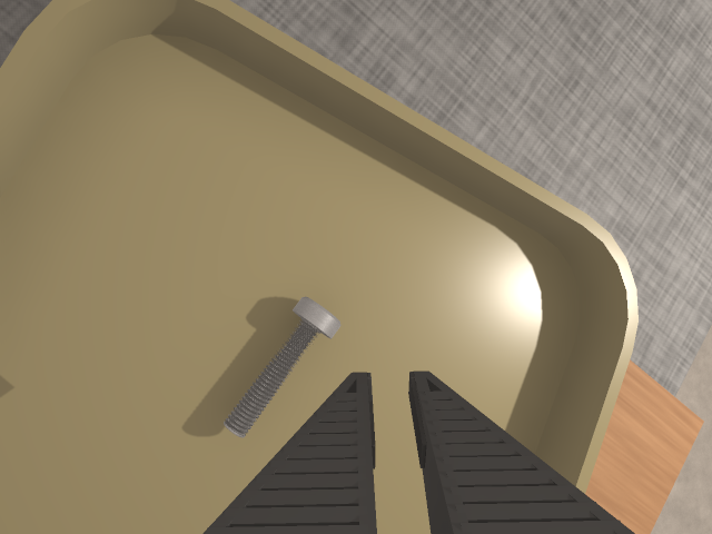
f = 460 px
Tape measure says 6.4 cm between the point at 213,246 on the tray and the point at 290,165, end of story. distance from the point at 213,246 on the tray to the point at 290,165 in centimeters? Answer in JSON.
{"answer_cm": 6.4}
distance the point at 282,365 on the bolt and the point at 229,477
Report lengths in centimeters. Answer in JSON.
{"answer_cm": 7}
